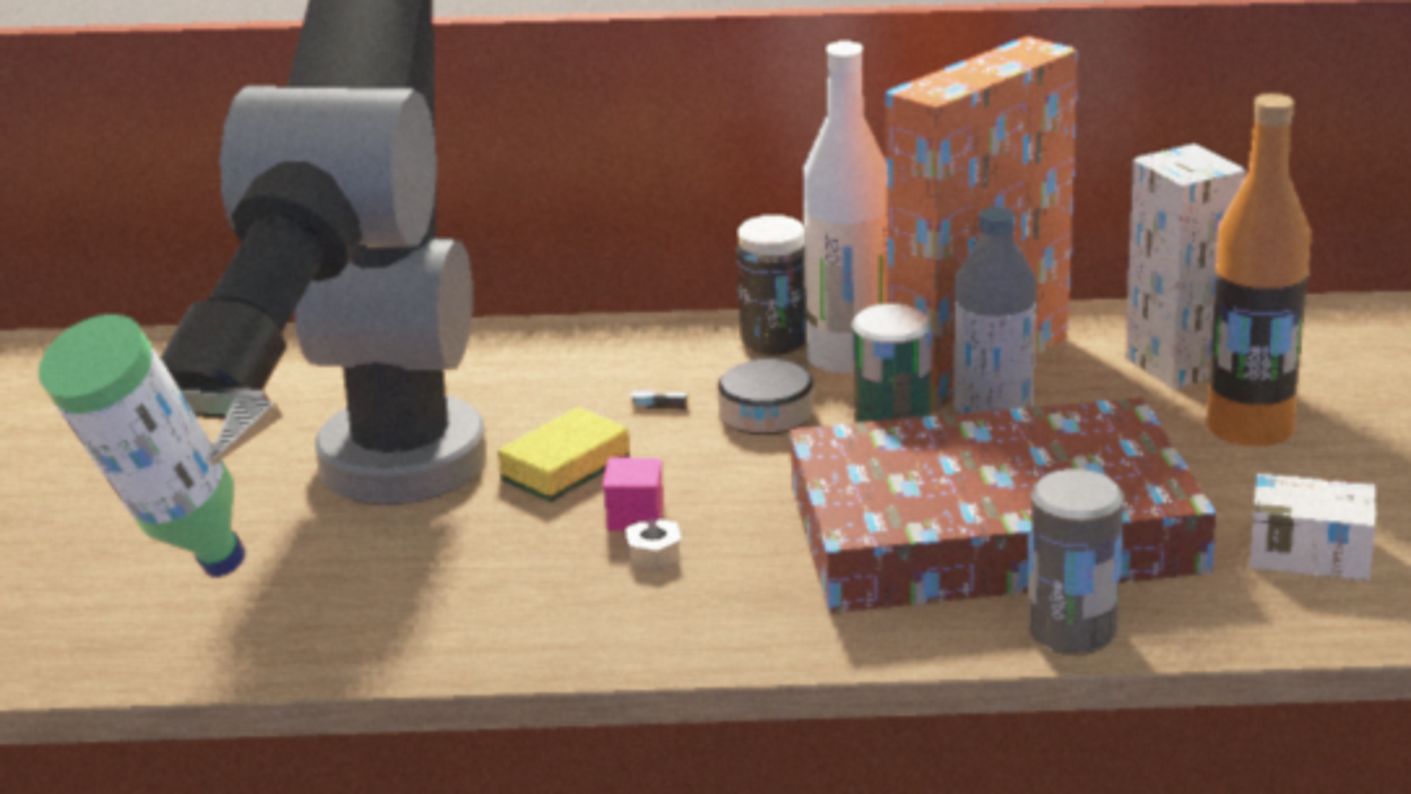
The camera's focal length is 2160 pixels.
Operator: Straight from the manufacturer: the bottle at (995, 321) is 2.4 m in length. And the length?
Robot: 2.4 m can't be right. It looks like about 0.18 m.
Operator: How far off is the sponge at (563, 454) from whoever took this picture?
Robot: 1.8 m
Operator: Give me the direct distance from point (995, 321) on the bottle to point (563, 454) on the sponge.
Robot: 0.38 m
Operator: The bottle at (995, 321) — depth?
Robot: 1.83 m
